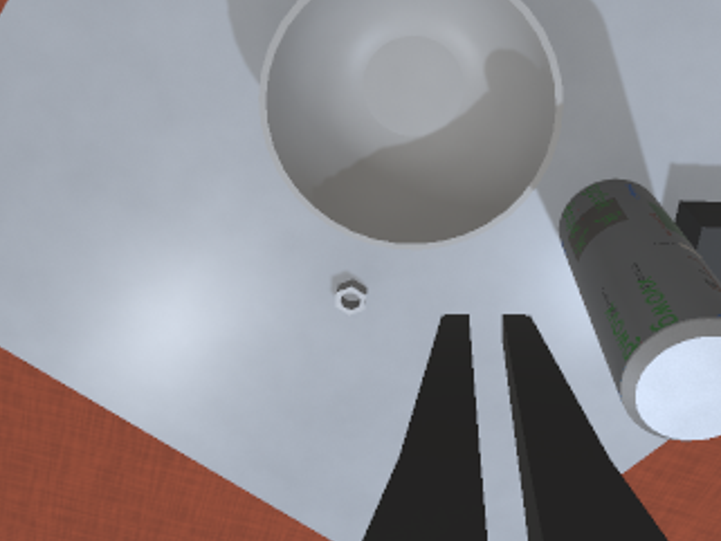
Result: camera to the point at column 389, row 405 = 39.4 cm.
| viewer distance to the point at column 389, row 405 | 39.4 cm |
